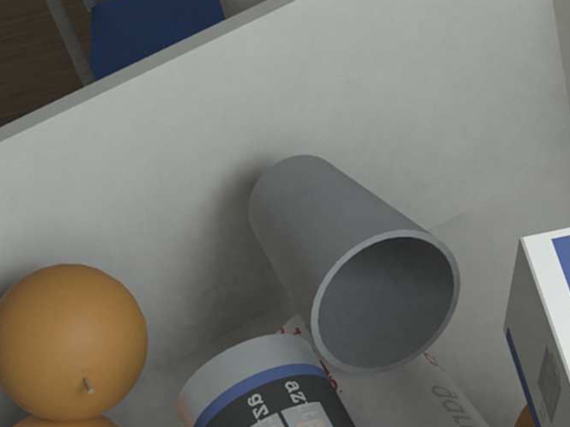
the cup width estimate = 61 mm
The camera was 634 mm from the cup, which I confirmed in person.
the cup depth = 634 mm
